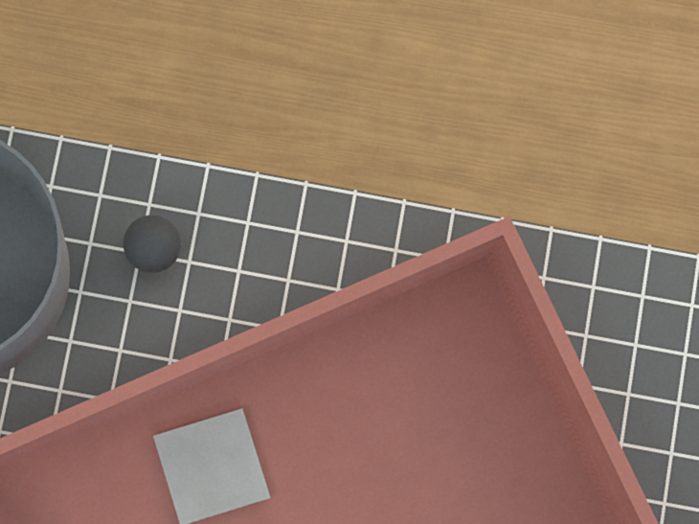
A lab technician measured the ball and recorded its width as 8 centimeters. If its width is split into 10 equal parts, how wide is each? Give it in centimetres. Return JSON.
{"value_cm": 0.8}
